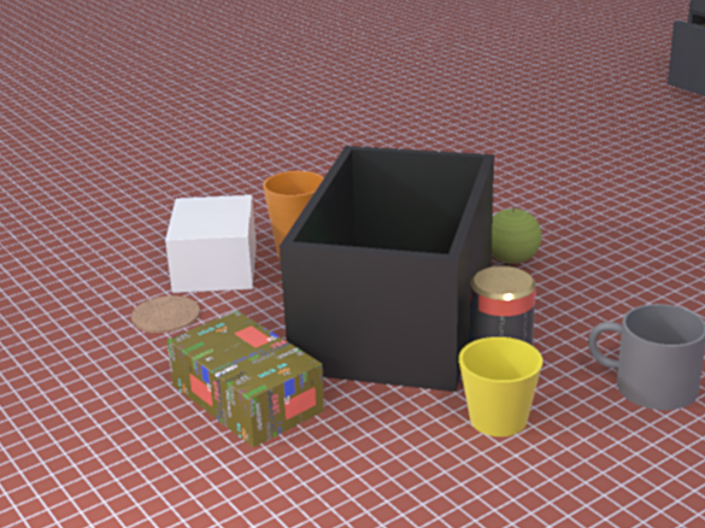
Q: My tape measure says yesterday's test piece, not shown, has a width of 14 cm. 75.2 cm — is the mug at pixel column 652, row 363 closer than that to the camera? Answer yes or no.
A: no
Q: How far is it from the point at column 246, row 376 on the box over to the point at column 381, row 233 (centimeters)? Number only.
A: 40
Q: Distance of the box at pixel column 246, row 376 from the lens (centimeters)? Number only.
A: 119
